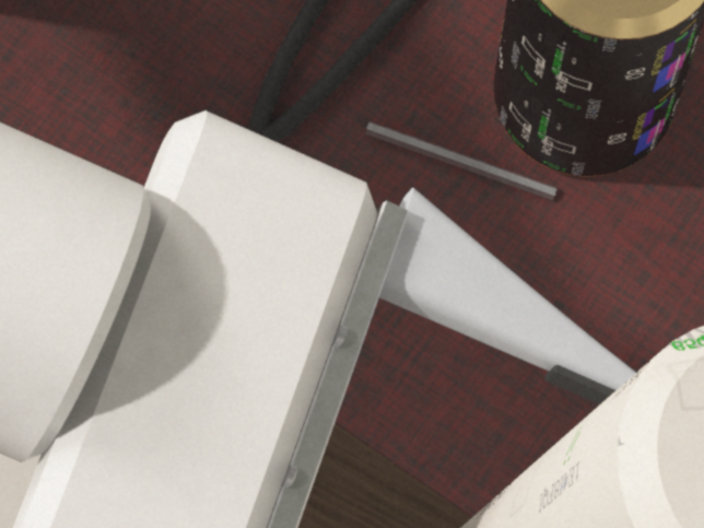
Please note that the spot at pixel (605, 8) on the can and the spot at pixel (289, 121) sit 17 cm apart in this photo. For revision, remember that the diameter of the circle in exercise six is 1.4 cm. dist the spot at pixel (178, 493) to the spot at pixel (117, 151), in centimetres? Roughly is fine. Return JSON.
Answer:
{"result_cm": 40}
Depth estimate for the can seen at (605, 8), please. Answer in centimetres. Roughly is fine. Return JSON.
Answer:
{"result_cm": 123}
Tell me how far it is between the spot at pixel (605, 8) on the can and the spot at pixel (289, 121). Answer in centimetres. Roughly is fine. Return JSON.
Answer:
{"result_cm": 17}
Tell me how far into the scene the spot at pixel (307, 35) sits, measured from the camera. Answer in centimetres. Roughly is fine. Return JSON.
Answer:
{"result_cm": 138}
